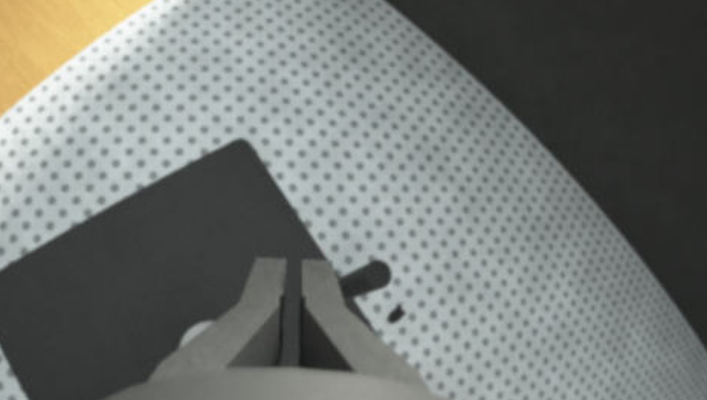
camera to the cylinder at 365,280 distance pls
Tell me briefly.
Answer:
Estimated at 0.388 metres.
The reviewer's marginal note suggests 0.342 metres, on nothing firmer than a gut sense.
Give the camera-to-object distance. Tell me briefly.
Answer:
Depth: 0.388 metres.
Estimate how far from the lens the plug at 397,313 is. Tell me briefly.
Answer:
0.478 metres or so.
